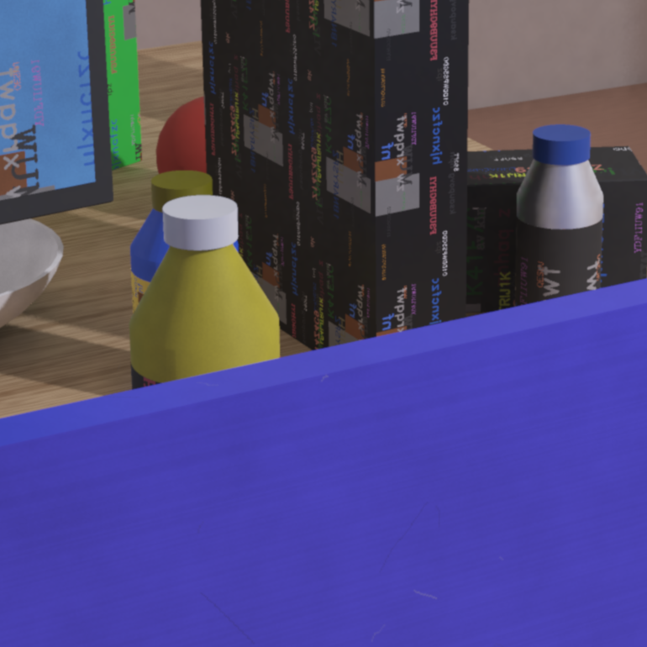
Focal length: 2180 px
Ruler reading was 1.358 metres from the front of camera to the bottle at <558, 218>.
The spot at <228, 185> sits 1.448 metres from the camera.
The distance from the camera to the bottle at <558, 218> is 1.358 metres.
